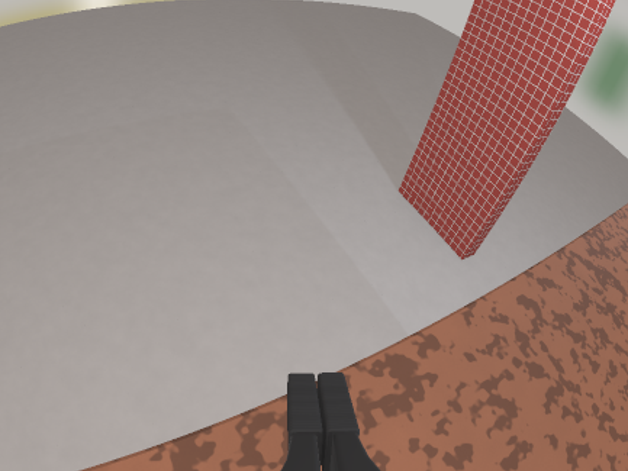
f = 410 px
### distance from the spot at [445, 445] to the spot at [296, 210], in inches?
58.6in

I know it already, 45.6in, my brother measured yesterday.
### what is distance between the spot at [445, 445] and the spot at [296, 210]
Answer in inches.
45.6in

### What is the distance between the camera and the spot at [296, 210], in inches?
49.9in

